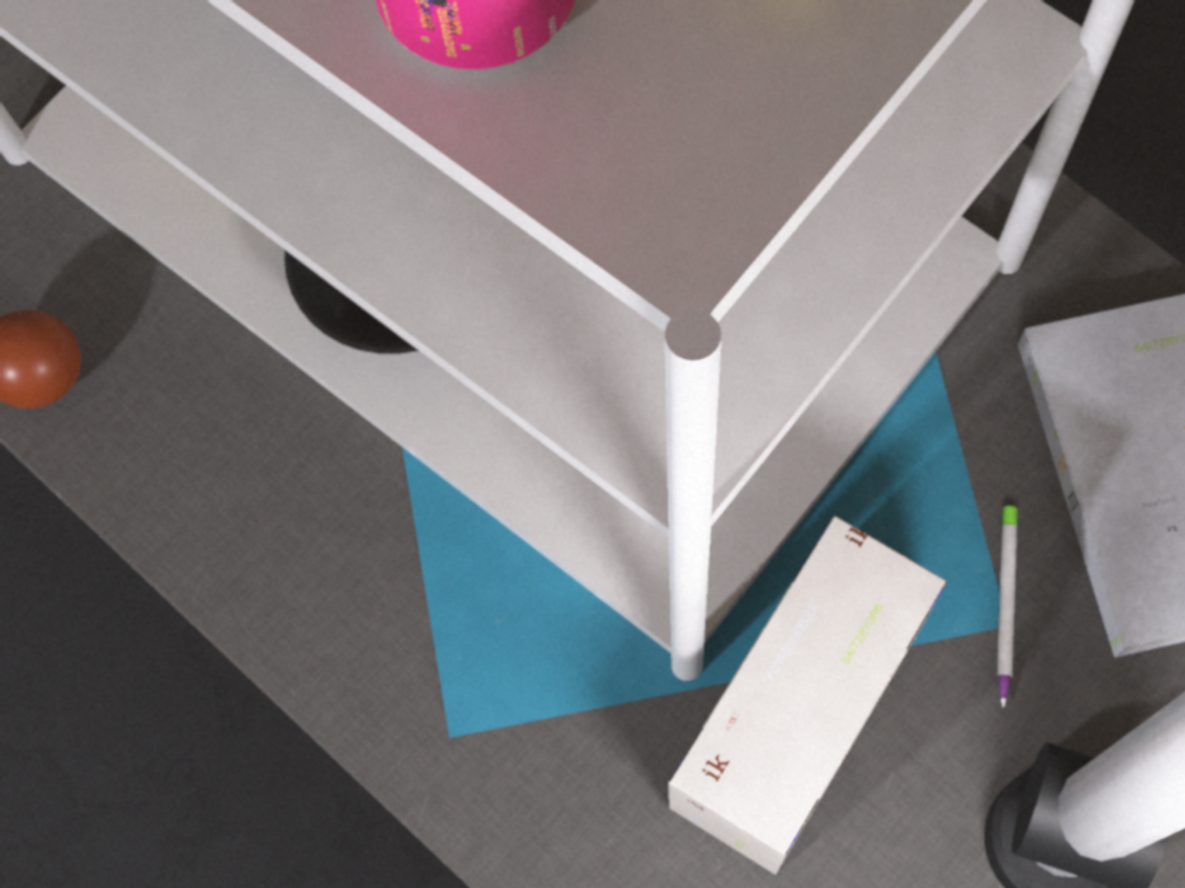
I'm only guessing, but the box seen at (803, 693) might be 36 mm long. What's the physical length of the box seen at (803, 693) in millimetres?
173
